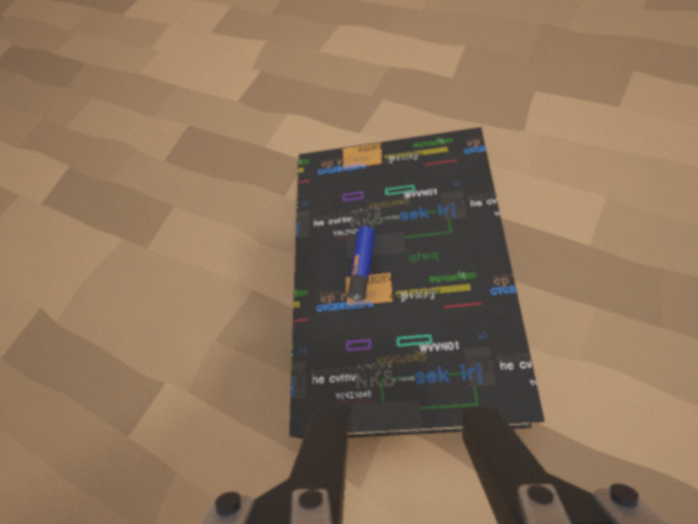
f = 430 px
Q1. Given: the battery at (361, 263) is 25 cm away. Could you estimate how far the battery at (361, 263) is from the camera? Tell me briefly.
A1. The depth is 25 cm.

